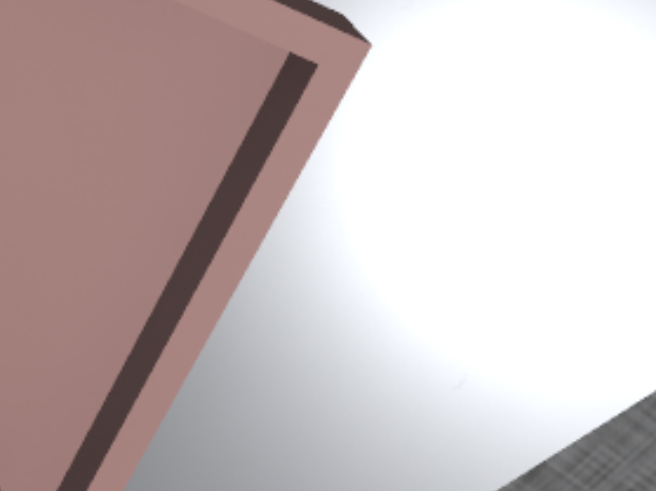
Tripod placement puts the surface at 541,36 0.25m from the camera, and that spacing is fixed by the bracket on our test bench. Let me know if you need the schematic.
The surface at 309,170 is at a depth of 0.252m.
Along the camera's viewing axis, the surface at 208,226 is 0.24m out.
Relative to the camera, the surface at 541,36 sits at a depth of 0.25m.
